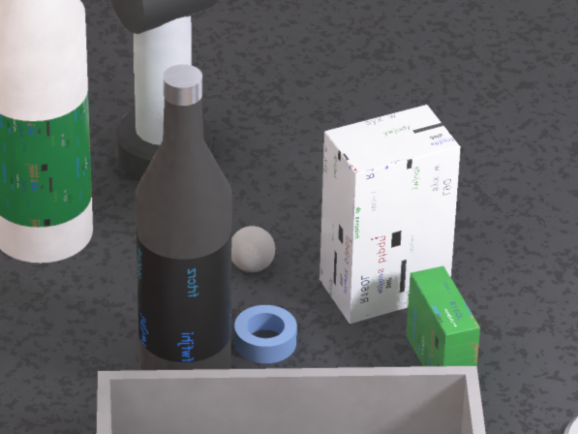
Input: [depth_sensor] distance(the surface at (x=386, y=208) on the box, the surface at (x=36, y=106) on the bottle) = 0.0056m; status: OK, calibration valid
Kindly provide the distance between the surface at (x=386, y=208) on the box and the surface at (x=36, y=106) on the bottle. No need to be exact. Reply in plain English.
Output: About 0.3m, going by the photo. Is 0.0056m a typo?
